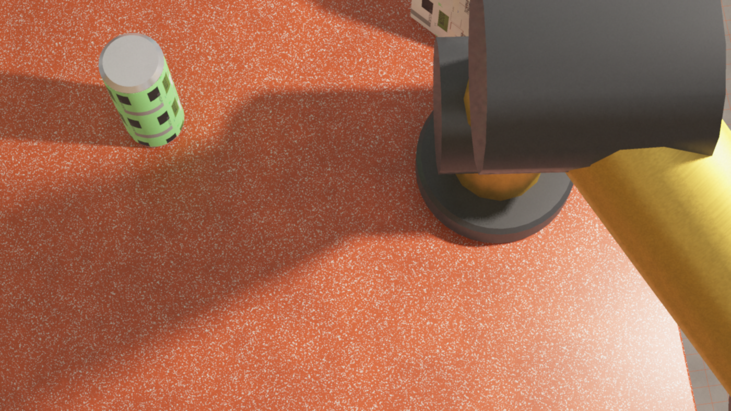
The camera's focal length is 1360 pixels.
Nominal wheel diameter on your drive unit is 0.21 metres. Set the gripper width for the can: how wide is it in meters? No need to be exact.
0.05 metres or so.

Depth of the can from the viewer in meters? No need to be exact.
Roughly 1.09 metres.

